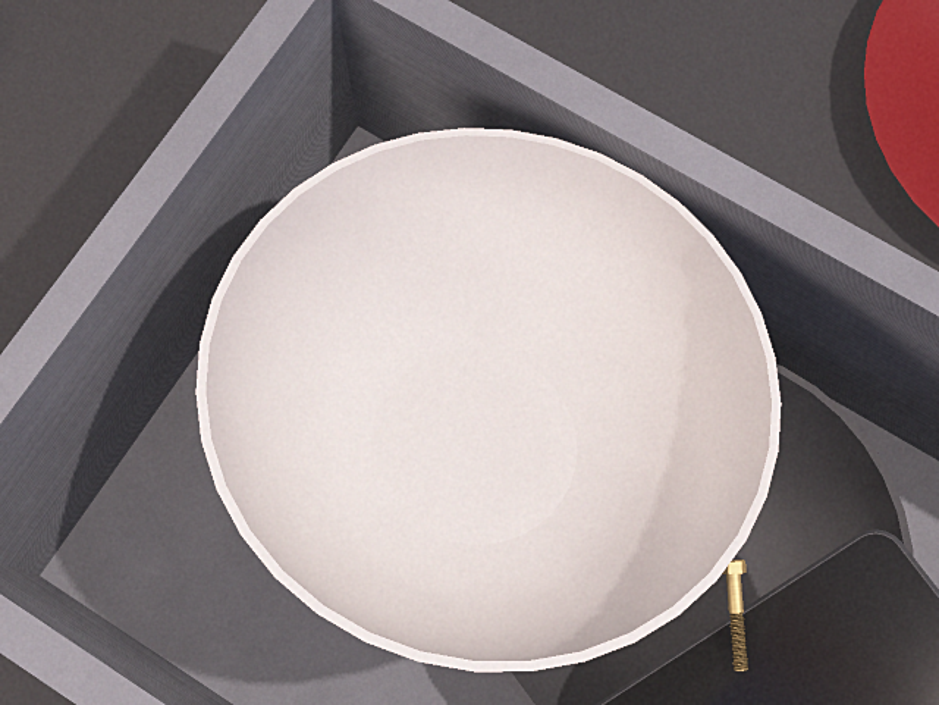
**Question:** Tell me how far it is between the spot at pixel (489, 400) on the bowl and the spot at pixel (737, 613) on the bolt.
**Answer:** 11.7 cm

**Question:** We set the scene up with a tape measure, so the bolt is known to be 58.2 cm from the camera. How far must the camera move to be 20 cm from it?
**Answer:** 38.2 cm

